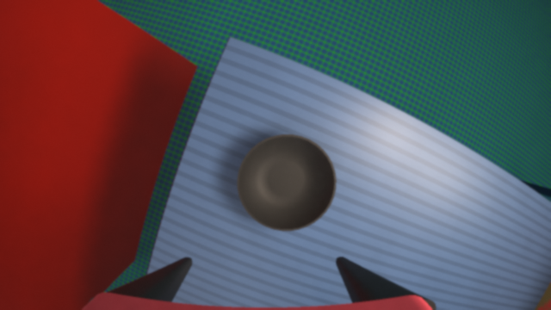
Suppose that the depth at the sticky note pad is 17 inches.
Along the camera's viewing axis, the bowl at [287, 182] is 17 inches out.
